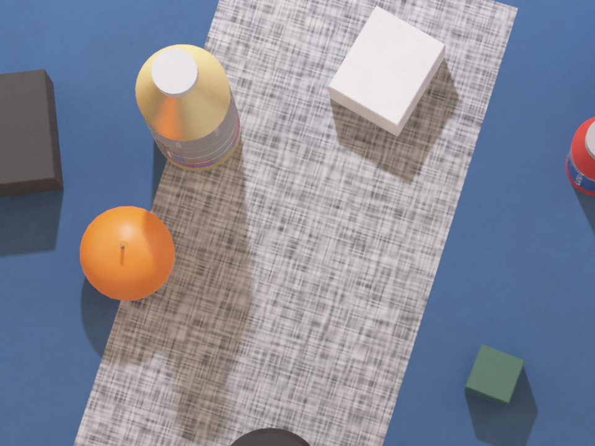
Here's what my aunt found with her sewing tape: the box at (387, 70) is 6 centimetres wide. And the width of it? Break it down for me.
True size = 6.0 cm (as stated)
There's nothing to calculate: the width is 6.0 cm.
